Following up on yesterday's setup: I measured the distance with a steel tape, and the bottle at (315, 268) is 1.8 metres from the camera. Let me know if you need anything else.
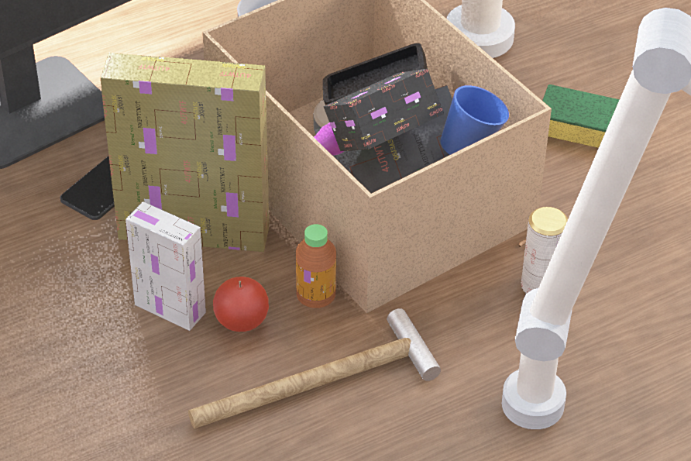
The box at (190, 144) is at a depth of 1.8 metres.
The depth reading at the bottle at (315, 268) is 1.8 metres.
